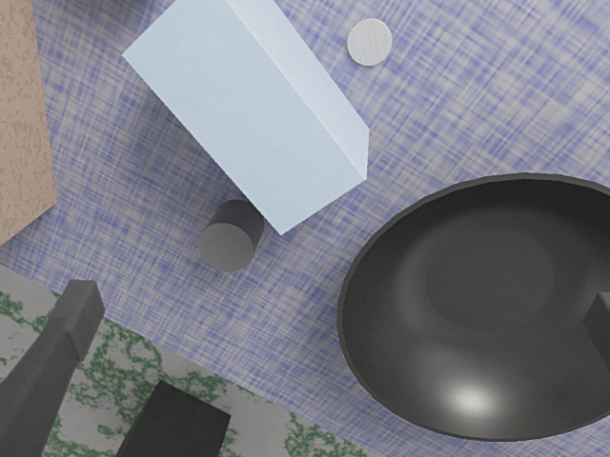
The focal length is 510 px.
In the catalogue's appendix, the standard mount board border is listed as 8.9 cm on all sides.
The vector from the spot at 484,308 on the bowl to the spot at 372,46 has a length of 16.8 cm.
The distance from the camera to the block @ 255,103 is 19.7 cm.
